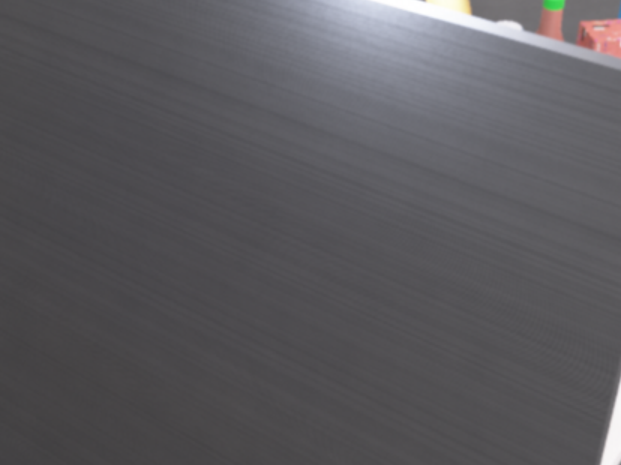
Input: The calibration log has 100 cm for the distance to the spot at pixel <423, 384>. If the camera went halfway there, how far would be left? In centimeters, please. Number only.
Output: 50
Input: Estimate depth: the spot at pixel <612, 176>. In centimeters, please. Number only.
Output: 79
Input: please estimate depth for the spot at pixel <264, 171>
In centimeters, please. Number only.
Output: 99
